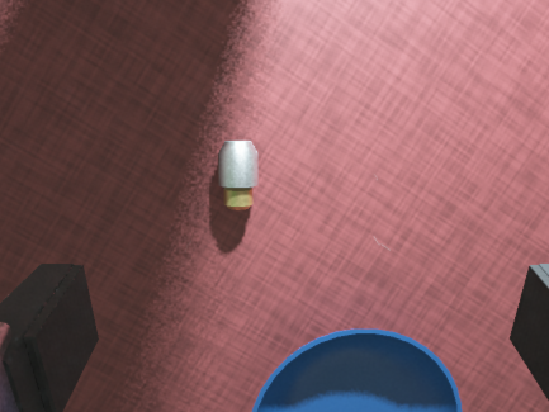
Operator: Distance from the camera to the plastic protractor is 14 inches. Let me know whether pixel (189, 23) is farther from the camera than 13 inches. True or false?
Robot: false
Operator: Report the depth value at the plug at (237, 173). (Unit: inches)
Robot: 10 inches
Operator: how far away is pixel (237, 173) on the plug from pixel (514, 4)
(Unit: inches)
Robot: 8 inches
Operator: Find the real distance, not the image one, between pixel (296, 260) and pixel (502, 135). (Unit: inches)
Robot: 6 inches
